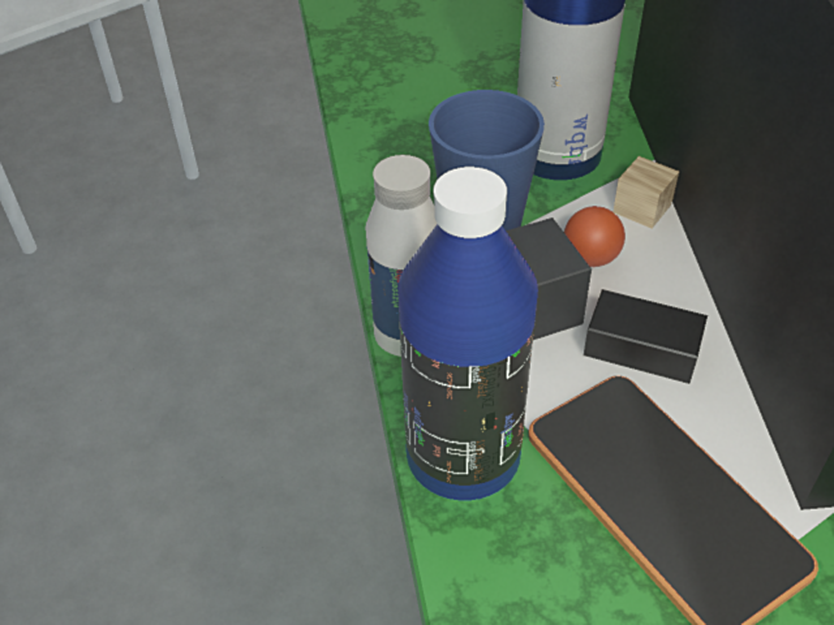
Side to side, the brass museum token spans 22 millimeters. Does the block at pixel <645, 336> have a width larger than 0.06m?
No.
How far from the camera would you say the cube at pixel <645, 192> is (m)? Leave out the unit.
0.637
